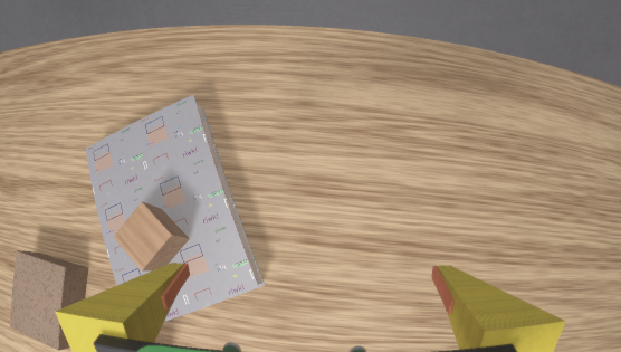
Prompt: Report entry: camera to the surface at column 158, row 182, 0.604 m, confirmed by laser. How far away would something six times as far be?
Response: 3.624 m

